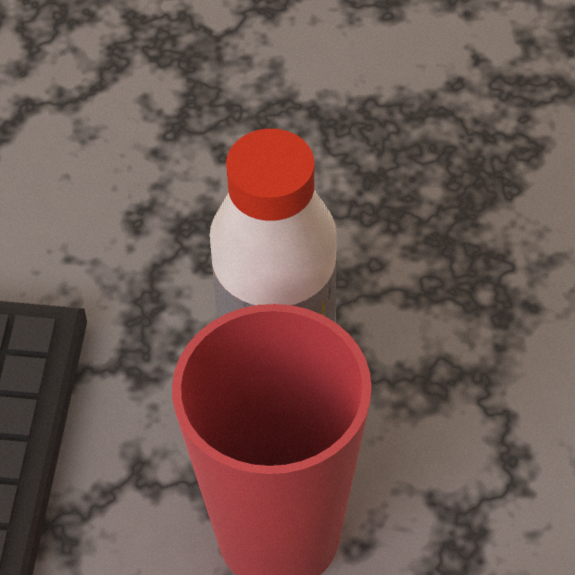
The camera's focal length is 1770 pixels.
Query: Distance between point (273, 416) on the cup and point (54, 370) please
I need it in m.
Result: 0.103
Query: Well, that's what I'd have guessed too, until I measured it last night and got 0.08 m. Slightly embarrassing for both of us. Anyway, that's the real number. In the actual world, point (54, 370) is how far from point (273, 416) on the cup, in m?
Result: 0.08
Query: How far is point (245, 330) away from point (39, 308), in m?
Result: 0.109
